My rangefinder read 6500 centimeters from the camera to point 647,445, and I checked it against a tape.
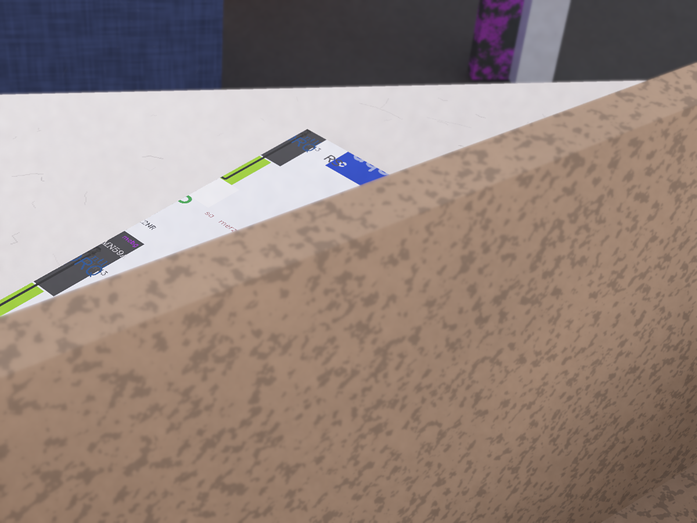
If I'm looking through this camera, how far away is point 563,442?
Depth: 33.1 centimeters.
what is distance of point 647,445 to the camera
That 6500 centimeters doesn't fit this picture. I'd estimate 37.2 centimeters.
